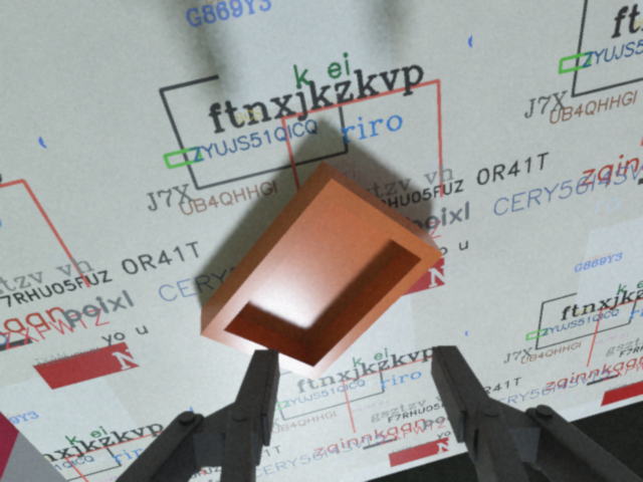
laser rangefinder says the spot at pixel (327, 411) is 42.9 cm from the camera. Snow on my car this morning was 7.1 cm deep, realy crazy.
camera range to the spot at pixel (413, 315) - 38.1 cm
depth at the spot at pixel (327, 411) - 42.9 cm
